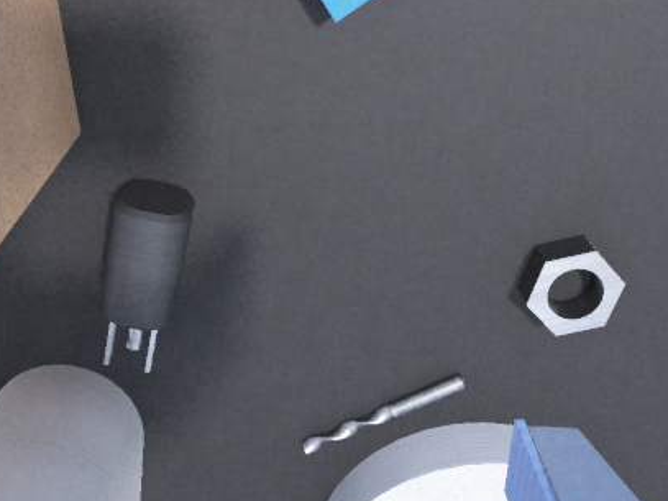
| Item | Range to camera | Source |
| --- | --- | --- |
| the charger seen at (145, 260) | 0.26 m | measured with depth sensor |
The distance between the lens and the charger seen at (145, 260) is 0.26 m.
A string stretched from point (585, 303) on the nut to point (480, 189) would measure 0.049 m.
